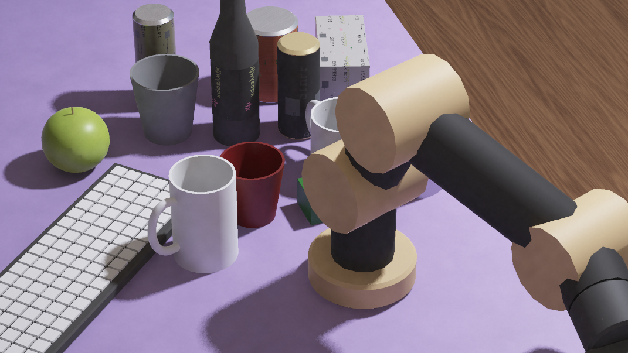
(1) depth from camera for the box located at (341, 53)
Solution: Around 1.99 meters
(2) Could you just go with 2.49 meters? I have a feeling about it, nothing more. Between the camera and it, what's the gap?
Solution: Around 1.99 meters
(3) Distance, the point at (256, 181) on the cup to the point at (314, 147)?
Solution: Around 0.13 meters
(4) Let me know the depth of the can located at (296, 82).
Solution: Around 1.9 meters
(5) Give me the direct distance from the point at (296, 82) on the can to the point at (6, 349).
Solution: Around 0.51 meters
